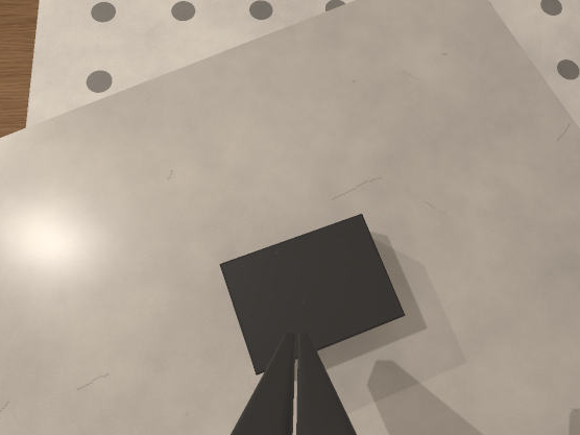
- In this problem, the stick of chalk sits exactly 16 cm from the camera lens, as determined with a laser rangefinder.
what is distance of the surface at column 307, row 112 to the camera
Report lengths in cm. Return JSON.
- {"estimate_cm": 25.3}
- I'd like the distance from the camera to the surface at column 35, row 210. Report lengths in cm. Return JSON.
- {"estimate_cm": 22.8}
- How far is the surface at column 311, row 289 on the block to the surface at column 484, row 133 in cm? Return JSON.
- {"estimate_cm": 16.5}
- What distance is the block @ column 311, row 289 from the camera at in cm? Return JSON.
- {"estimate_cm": 19.1}
